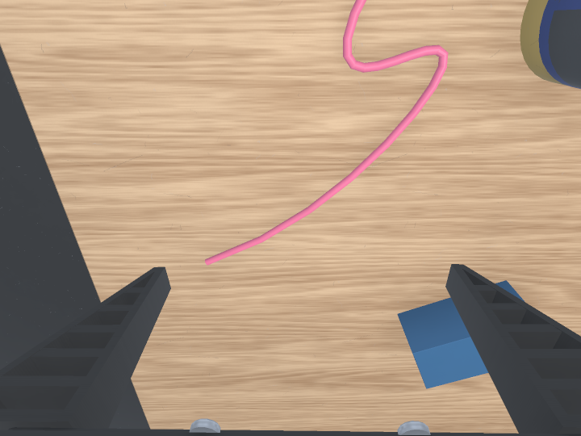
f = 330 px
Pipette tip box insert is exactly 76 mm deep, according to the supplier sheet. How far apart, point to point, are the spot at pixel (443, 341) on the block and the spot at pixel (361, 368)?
around 99 mm
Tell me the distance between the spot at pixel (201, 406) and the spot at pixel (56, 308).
around 1190 mm
